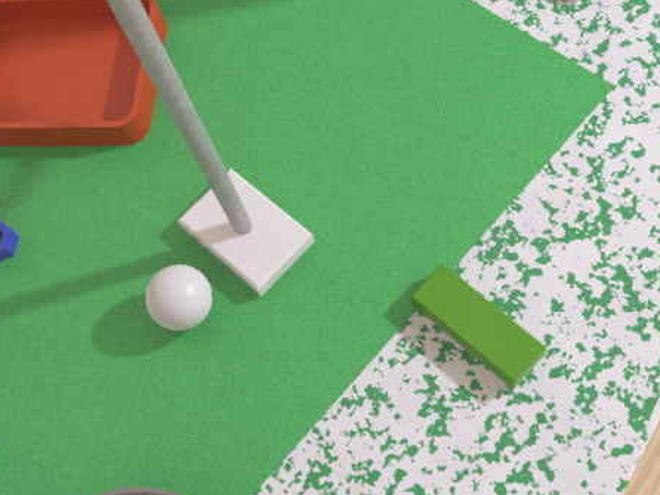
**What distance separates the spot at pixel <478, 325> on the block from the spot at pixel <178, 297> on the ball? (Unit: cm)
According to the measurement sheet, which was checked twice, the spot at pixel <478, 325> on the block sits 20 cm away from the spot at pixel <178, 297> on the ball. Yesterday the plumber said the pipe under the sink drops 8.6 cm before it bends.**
20

